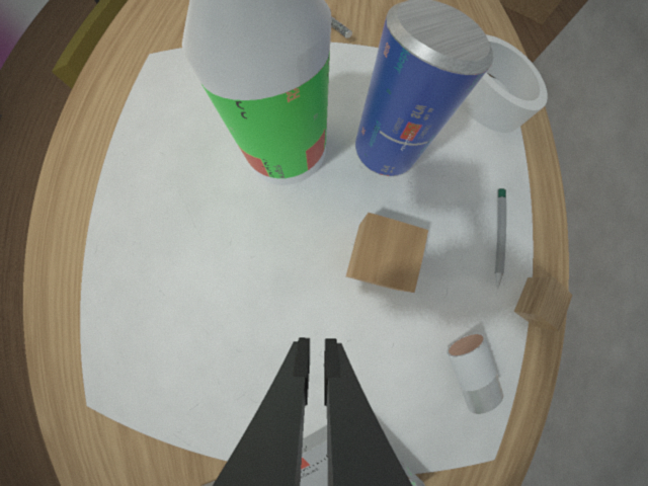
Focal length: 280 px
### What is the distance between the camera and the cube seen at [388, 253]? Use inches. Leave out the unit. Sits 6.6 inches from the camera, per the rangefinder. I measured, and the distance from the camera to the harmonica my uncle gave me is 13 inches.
6.6

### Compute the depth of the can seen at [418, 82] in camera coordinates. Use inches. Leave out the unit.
4

